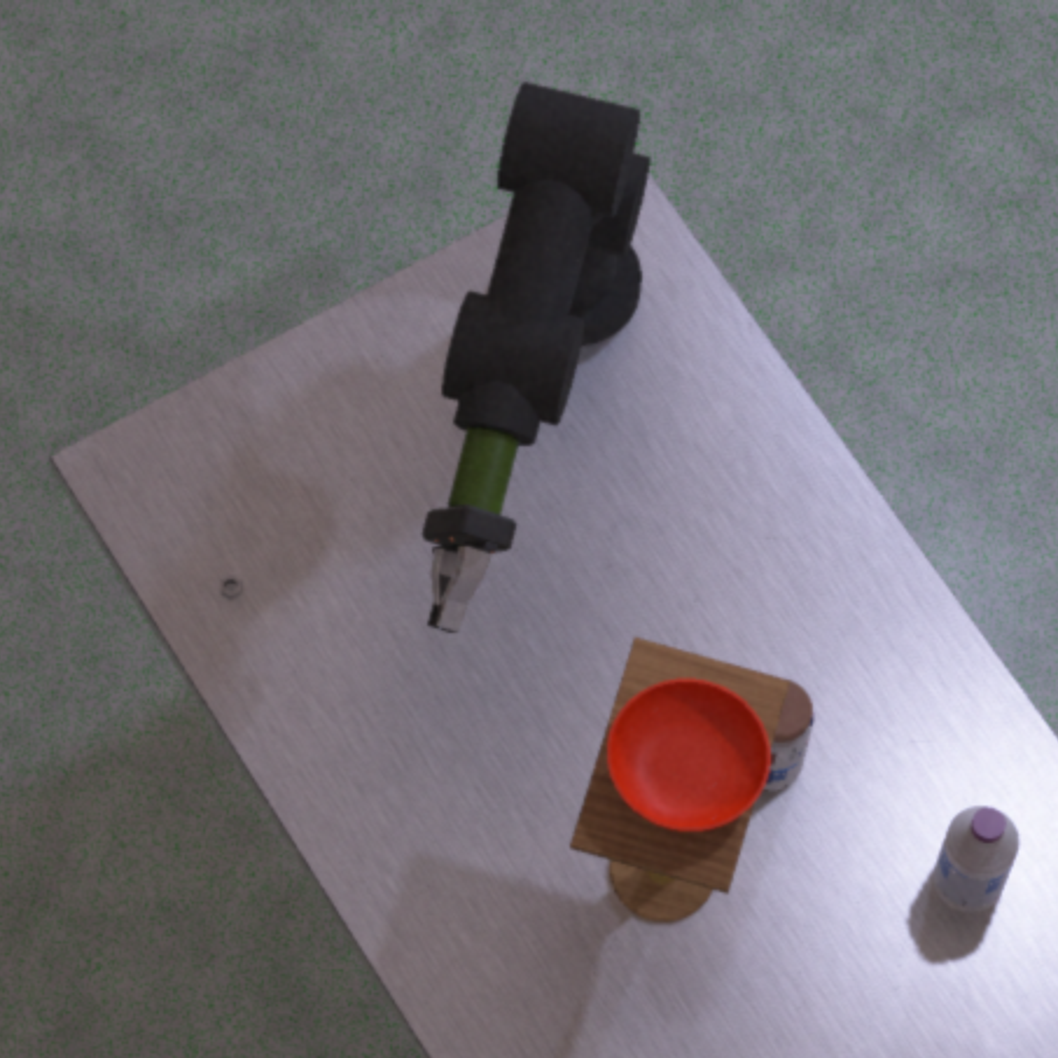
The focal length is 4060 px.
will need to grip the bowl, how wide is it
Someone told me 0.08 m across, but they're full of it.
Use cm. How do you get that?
Depth ≈ 348.0 cm
Edges: (608, 755), (769, 755)
Size in pixels = 769 - 608 = 161 px
Physical size = depth * size in pixels / focal length = 348.0 * 161 / 4060 = 13.8 cm
